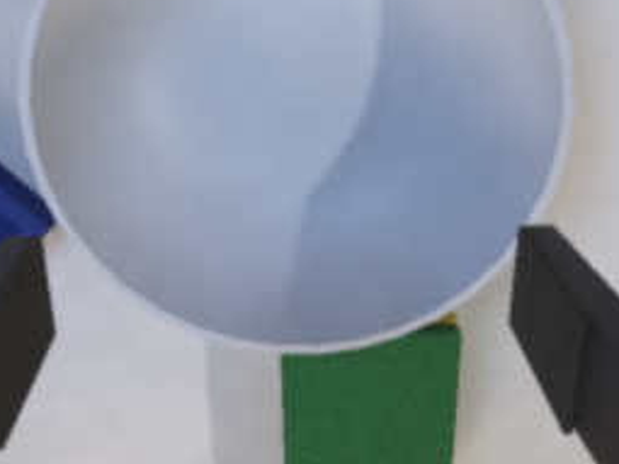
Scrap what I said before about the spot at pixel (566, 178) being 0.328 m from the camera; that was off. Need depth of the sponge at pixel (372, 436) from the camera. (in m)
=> Close to 0.281 m.
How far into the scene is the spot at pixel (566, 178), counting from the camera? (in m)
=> Roughly 0.263 m.
